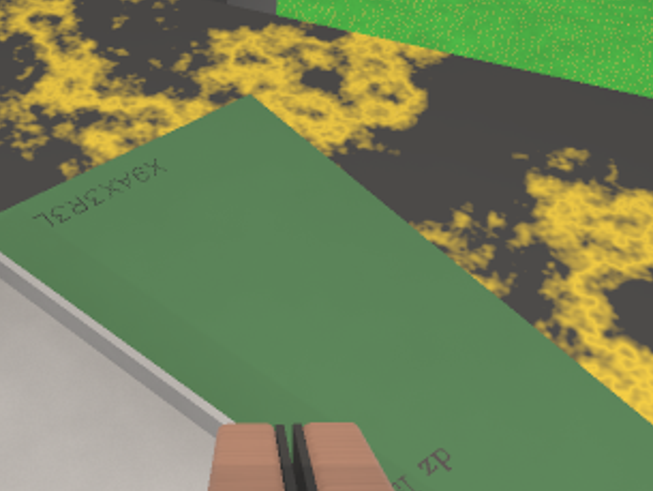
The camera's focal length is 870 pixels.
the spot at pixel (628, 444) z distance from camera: 28 cm
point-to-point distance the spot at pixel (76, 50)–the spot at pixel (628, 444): 28 cm
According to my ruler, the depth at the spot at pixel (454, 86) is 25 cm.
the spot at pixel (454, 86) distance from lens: 25 cm
